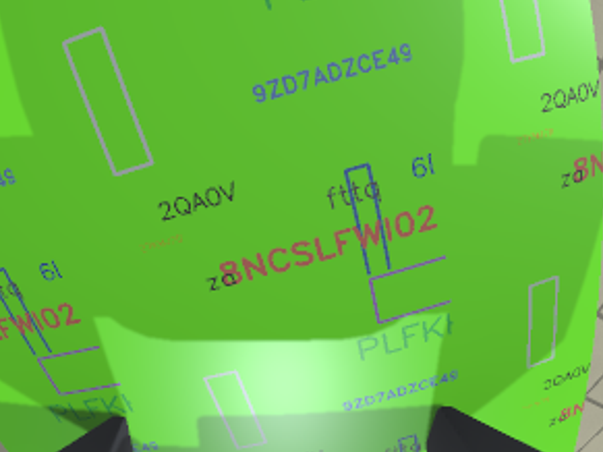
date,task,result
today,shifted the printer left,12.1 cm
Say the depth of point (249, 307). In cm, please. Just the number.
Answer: 9.6
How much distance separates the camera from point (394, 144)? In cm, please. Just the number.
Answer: 8.5
